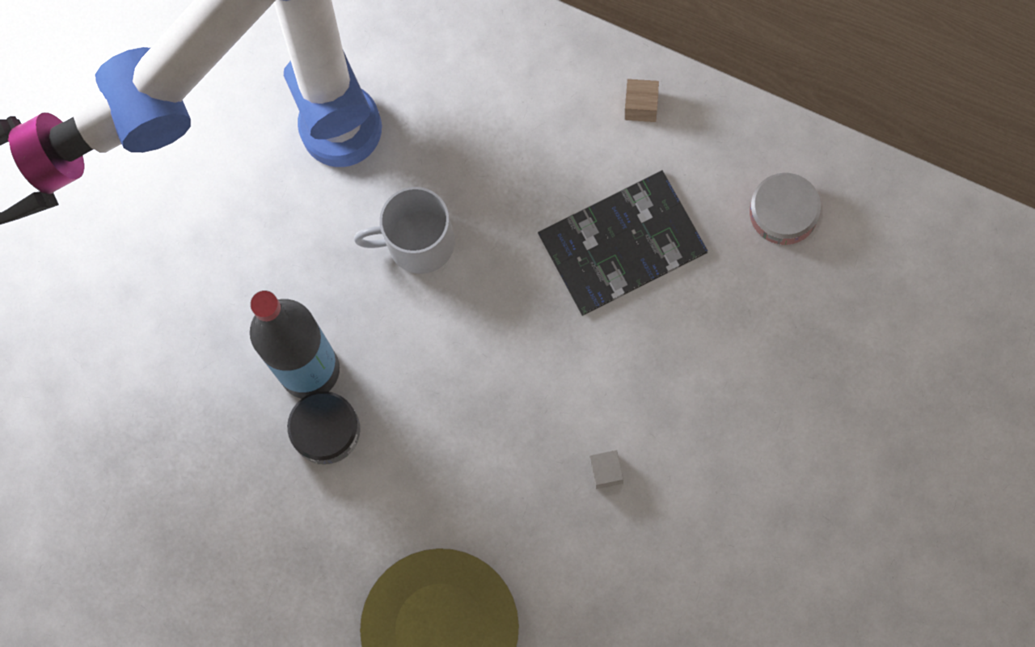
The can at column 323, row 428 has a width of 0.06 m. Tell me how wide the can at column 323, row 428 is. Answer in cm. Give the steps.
Real size ≈ 6.0 cm (given)
There's nothing to calculate: the width is 6.0 cm.
